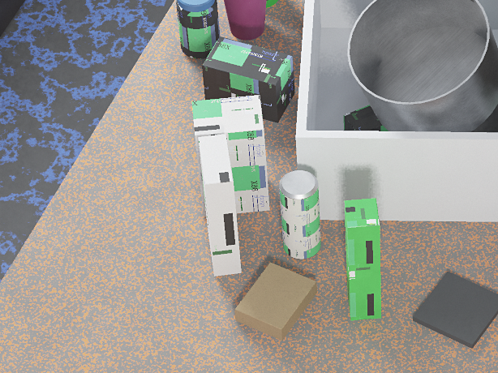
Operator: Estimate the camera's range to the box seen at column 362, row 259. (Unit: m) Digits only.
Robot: 2.98
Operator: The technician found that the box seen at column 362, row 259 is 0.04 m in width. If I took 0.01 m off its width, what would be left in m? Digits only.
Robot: 0.03
